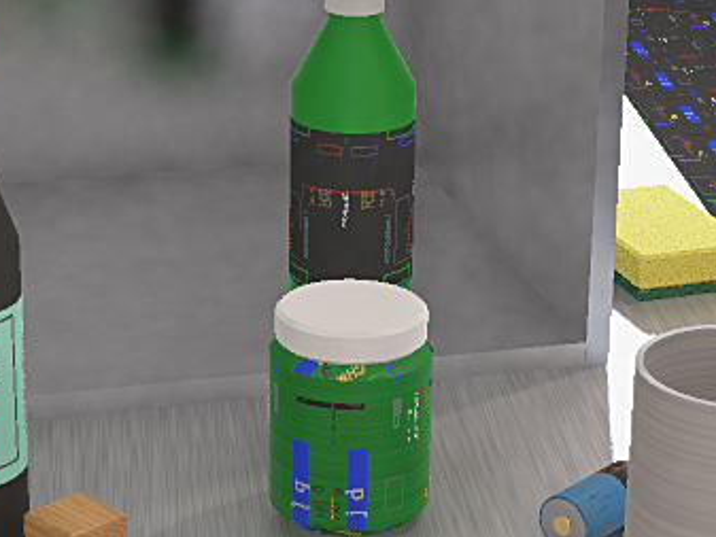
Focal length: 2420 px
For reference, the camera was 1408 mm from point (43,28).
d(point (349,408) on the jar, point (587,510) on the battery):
110 mm
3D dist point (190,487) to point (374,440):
108 mm
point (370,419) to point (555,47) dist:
289 mm
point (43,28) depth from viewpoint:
1408 mm
